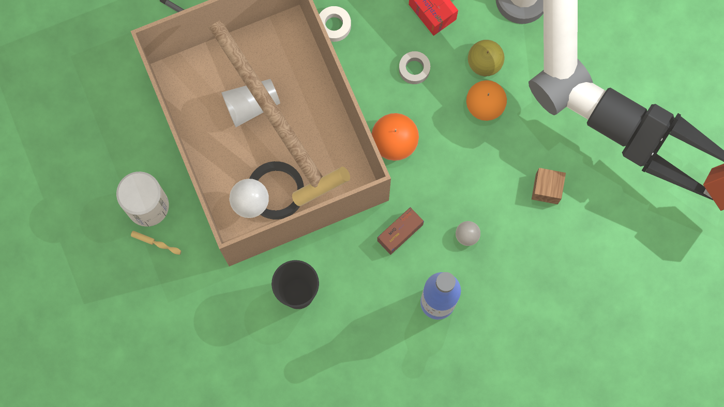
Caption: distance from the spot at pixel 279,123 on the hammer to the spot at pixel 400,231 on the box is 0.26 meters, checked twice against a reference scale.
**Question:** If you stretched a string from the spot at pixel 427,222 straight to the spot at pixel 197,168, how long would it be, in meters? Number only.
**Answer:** 0.39

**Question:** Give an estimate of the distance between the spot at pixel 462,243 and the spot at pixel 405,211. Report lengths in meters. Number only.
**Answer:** 0.1

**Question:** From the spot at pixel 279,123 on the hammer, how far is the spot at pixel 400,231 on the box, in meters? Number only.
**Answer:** 0.26

